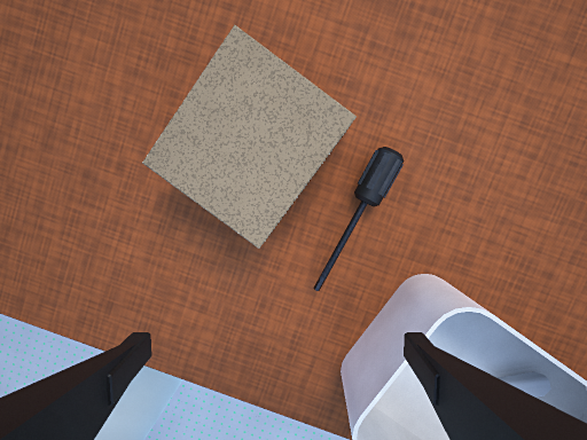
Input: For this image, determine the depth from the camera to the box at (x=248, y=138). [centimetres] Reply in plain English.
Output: Maybe 20.9 centimetres.
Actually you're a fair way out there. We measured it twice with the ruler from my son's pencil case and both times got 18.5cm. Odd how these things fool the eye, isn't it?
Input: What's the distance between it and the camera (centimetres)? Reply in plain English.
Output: 18.5 centimetres.
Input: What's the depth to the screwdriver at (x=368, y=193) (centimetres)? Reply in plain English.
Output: The depth is 22.6 centimetres.
